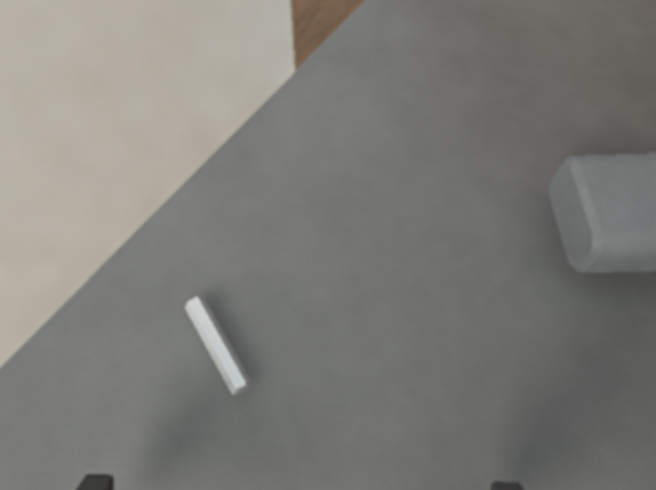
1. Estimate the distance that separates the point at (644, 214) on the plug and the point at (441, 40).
12.8 cm.
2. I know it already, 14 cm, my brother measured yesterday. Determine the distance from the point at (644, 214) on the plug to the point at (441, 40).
14 cm.
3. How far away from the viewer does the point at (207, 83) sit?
82.2 cm.
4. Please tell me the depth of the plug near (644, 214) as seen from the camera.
20.3 cm.
